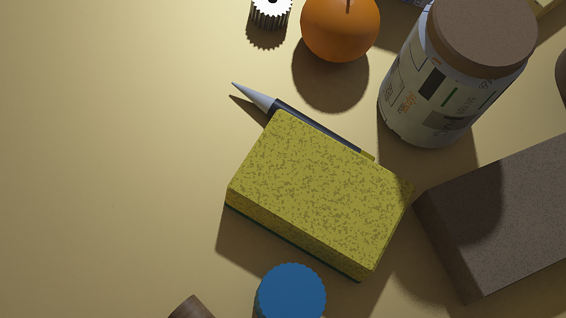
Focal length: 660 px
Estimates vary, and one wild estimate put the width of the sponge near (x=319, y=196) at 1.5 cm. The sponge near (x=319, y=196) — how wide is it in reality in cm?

8 cm

